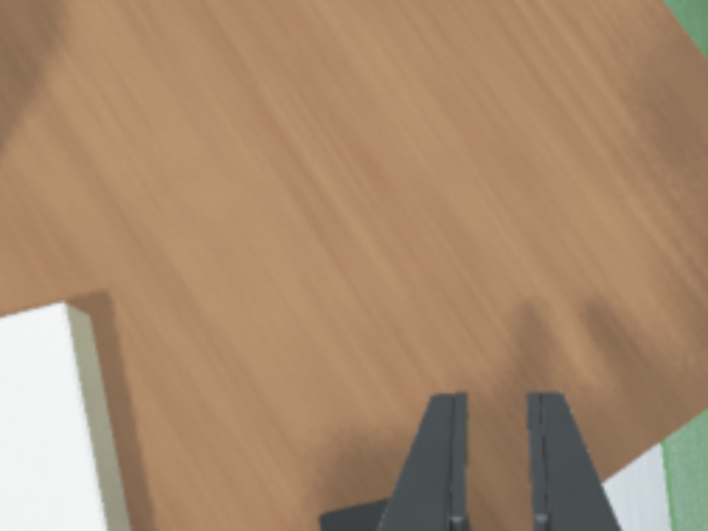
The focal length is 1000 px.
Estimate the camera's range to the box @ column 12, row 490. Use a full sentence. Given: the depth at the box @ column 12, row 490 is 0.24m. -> The box @ column 12, row 490 has a depth from the camera of 0.24m.
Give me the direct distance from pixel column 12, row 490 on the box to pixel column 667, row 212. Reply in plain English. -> Straight-line distance, pixel column 12, row 490 on the box to pixel column 667, row 212: 0.178m.
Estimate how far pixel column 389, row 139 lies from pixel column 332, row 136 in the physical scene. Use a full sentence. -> From pixel column 332, row 136 to pixel column 389, row 139 it is 0.016m.
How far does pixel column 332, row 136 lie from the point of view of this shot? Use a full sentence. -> The camera is separated from pixel column 332, row 136 by 0.279m.
